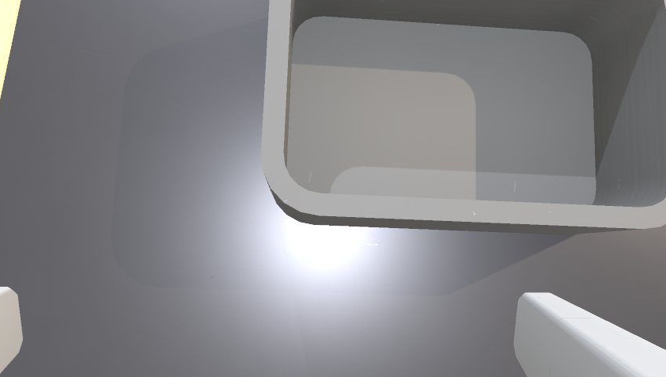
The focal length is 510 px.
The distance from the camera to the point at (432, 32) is 22.1 cm.
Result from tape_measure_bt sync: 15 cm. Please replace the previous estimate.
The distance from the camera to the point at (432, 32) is 15 cm.
